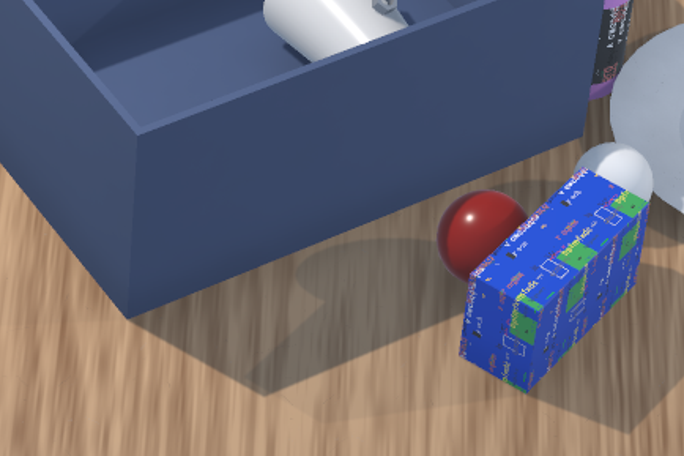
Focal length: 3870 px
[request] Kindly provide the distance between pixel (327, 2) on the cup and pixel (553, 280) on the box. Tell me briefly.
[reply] Roughly 0.31 m in a straight line.
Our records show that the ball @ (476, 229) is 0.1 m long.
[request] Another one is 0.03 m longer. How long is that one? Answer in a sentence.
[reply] Going by the figure you gave, it's 0.13 m.
